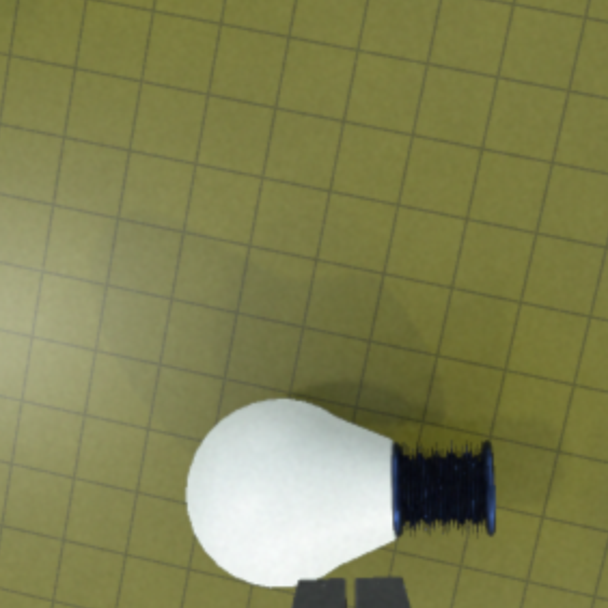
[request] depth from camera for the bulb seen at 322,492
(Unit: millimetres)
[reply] Around 142 millimetres
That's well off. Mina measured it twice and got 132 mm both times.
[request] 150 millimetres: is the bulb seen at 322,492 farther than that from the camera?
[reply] No
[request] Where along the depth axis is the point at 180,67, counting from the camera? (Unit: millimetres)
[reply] Around 159 millimetres
